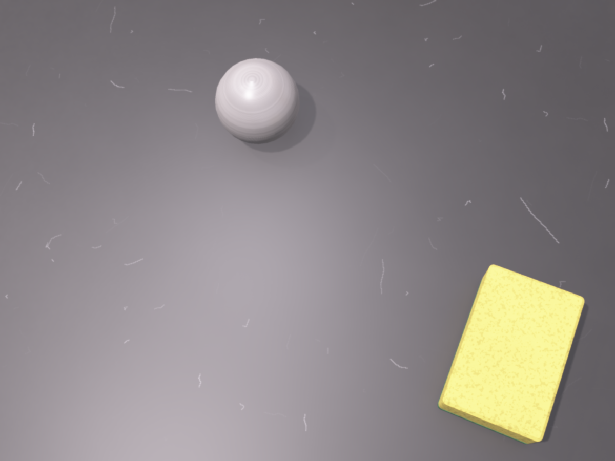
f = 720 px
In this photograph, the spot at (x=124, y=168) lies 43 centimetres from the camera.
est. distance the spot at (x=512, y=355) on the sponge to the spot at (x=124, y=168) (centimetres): 24.4
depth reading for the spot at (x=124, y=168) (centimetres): 43
